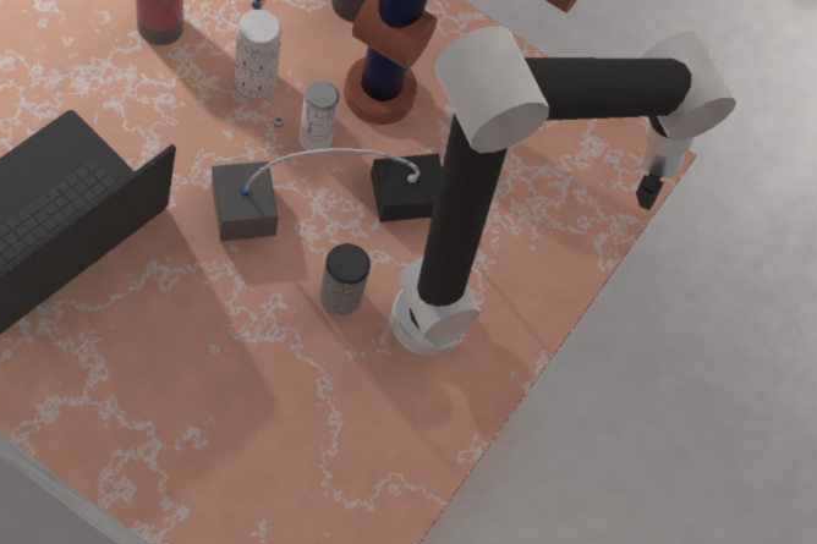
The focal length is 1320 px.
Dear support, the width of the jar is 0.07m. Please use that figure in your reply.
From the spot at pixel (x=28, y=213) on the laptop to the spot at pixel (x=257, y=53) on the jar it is 0.45m.
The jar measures 0.07m across.
